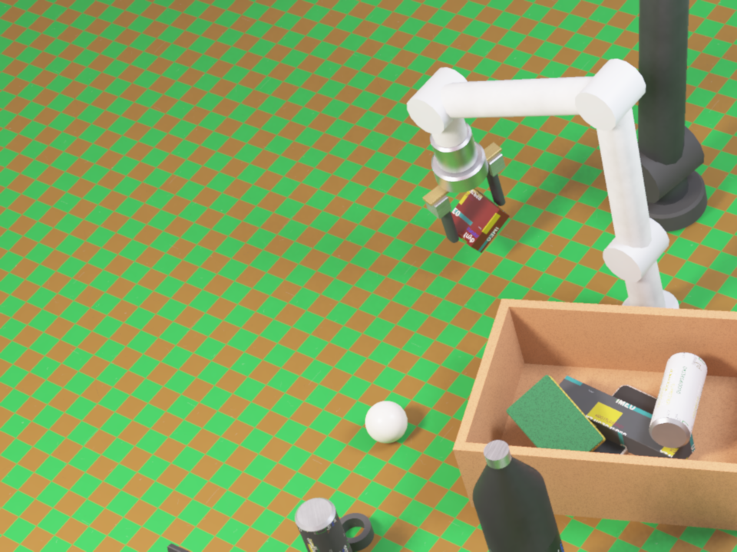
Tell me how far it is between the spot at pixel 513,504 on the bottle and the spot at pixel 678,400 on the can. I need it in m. 0.36 m
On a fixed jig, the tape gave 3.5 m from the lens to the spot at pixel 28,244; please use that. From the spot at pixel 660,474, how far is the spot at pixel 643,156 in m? 0.53 m
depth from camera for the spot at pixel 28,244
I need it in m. 3.5 m
